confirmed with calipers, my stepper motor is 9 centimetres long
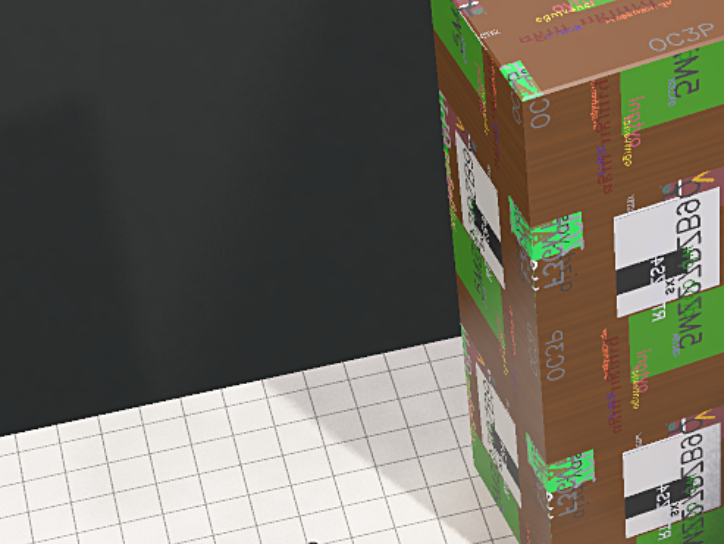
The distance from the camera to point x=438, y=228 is 133 centimetres.
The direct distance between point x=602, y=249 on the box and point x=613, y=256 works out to 0.5 centimetres.
